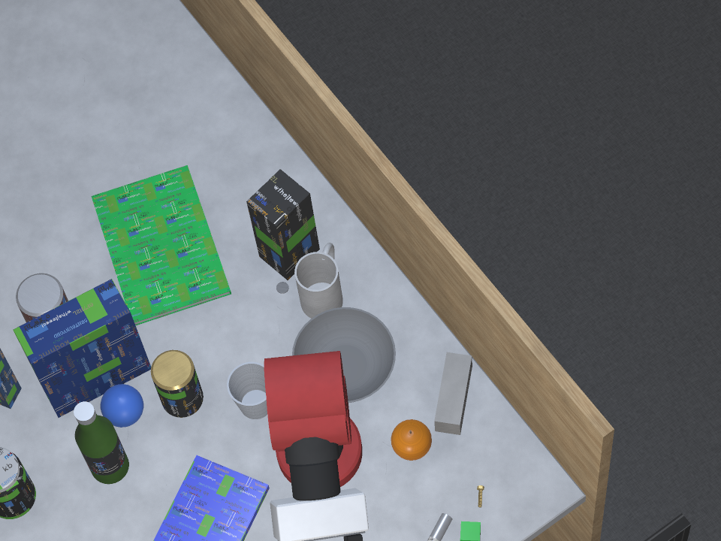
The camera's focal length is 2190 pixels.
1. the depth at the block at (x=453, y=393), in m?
Approx. 3.35 meters.
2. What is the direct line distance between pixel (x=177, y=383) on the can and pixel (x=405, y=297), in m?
Approx. 0.41 meters.
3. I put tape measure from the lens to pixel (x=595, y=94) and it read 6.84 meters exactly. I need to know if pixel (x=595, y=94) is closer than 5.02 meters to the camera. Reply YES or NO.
NO.
